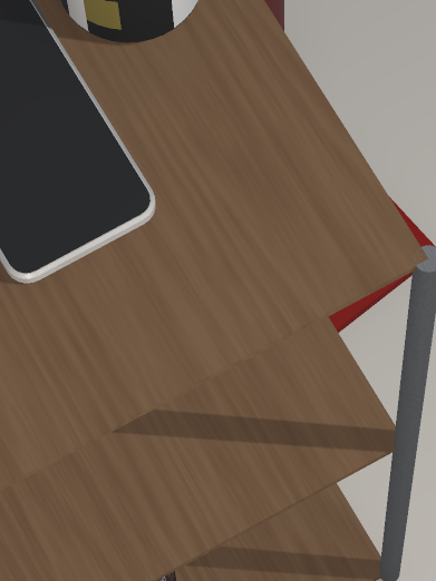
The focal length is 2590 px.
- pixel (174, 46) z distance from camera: 115 cm.
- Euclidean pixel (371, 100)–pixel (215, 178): 59 cm.
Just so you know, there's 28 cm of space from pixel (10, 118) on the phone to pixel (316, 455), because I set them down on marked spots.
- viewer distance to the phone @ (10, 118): 105 cm.
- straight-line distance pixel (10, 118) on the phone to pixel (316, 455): 28 cm.
